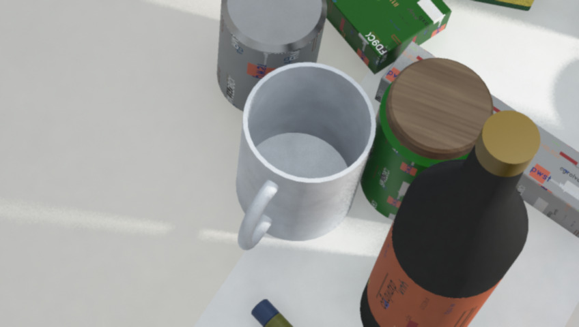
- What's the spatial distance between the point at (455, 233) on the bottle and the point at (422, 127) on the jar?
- Estimated: 14 centimetres.
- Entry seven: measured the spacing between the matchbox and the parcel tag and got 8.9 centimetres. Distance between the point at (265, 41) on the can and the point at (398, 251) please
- Around 19 centimetres.
